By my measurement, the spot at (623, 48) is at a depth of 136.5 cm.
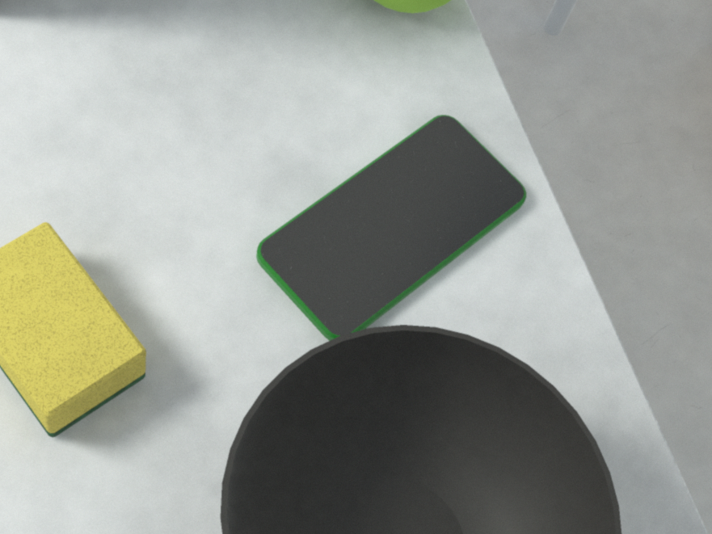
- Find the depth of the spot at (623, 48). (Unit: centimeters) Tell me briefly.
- The camera is 136.5 cm from the spot at (623, 48).
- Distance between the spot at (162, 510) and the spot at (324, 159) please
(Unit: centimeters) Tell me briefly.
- It comes to 17 cm.
